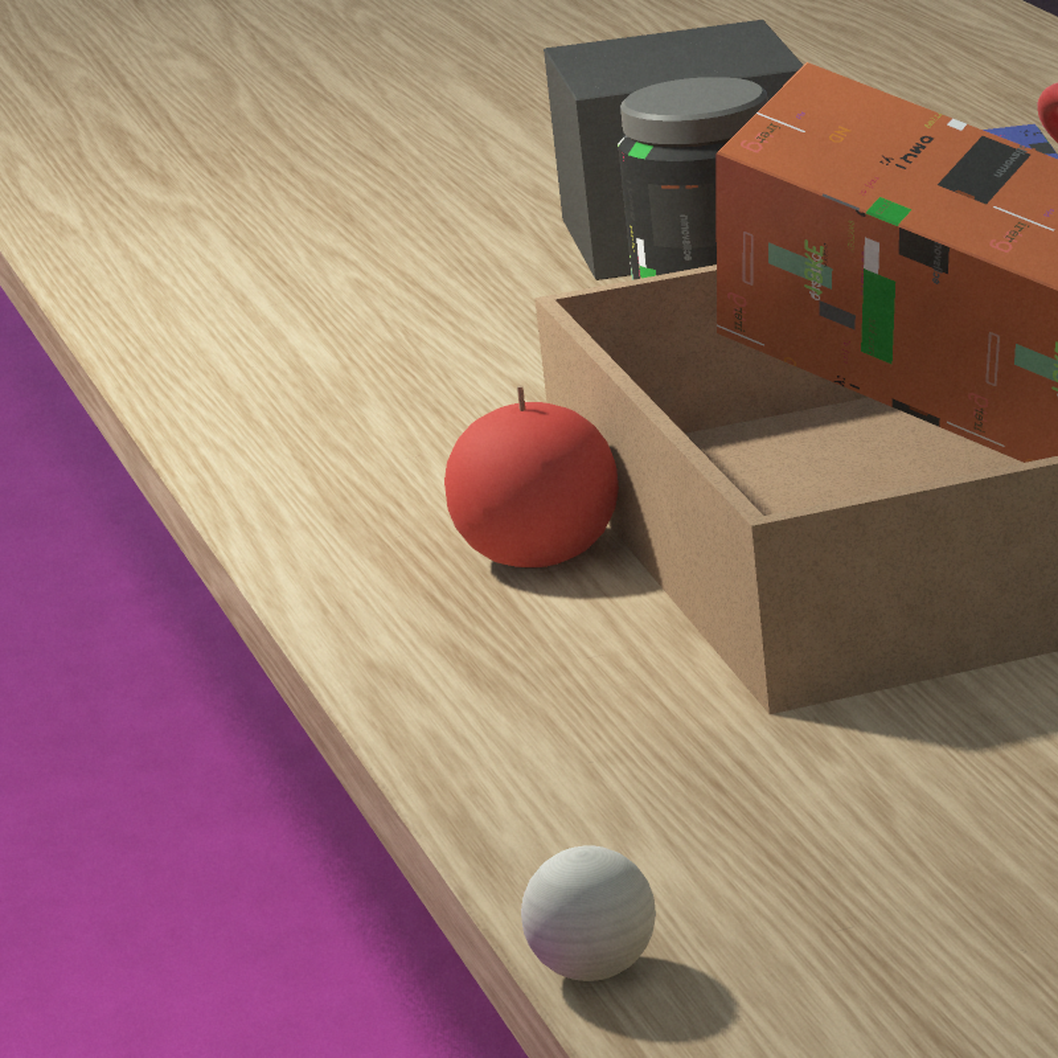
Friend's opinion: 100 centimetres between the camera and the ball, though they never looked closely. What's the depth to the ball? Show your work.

Real size ≈ 4.2 cm
Opposite edges: (535, 873), (640, 952)
Size in pixels = √((640 - 535)² + (952 - 873)²) = 131 px
Focal length ≈ 3700 px
Distance from the camera = focal length × real size / size in pixels = 3700 × 4.2 / 131 = 118.6 cm
